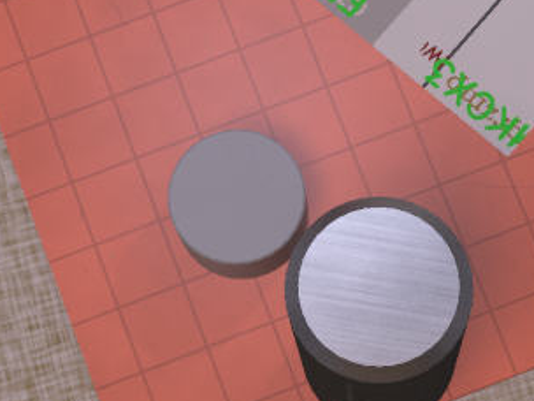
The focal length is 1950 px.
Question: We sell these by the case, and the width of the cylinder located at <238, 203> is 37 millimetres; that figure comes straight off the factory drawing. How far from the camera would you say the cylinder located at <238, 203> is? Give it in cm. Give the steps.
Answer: Real size = 3.7 cm (your figure)
Endpoints: (180, 233), (301, 173)
Size in pixels = sqrt((301 - 180)^2 + (233 - 173)^2) = 135 px
Distance from the camera = focal length * real size / size in pixels = 1950 * 3.7 / 135 = 53.4 cm
